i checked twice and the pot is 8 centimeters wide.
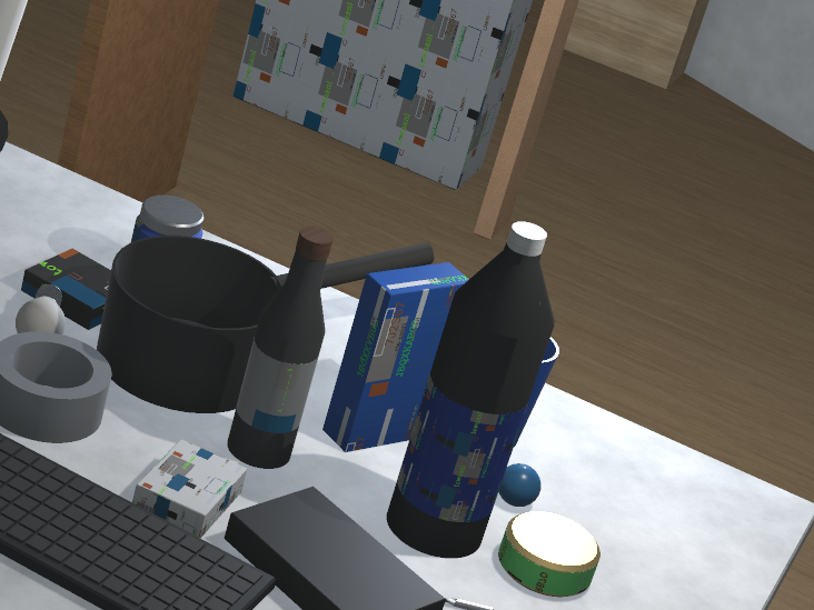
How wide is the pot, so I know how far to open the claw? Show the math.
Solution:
Real size = 8.0 cm, as given
Answer: 8.0 cm
